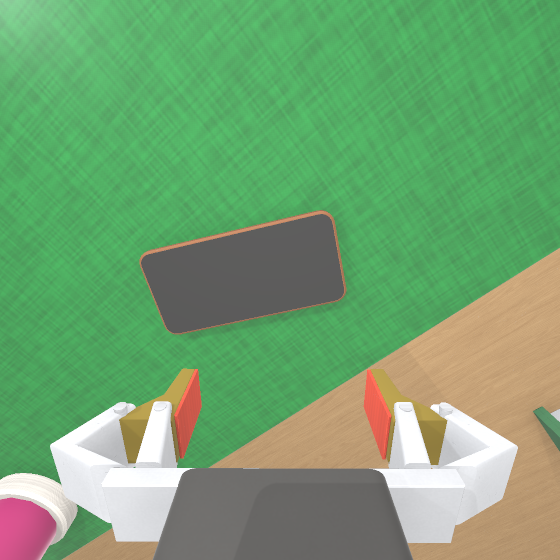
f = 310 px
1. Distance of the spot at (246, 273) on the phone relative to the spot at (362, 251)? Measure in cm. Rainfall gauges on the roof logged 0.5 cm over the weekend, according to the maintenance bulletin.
9.1 cm
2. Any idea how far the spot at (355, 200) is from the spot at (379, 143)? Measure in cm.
4 cm
